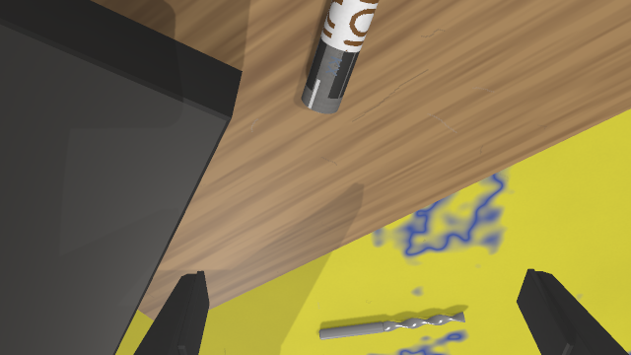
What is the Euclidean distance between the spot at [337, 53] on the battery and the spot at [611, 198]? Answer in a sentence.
Going straight from the spot at [337, 53] on the battery to the spot at [611, 198] covers 0.11 m.
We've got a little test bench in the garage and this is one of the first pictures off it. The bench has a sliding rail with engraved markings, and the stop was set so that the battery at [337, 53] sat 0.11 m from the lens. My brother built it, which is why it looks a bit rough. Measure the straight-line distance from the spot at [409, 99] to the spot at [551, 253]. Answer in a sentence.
The direct distance between the spot at [409, 99] and the spot at [551, 253] works out to 0.09 m.
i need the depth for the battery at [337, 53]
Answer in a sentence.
Relative to the camera, the battery at [337, 53] sits at a depth of 0.11 m.
